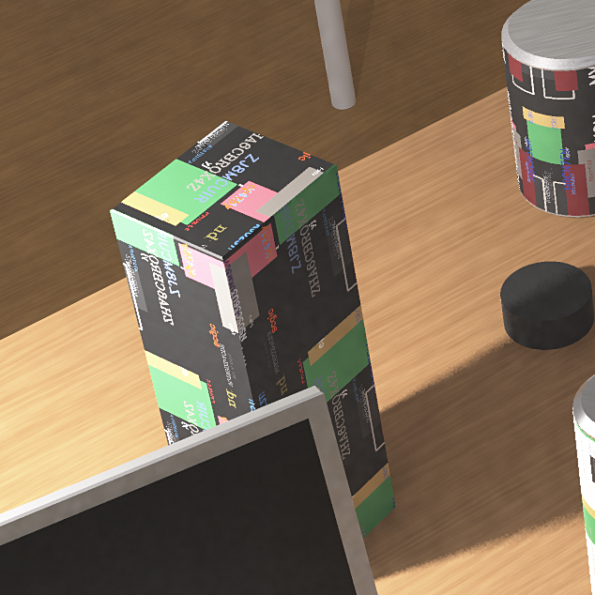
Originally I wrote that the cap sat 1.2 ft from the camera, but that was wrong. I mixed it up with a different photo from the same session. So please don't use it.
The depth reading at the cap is 4.4 ft.
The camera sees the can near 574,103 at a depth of 4.5 ft.
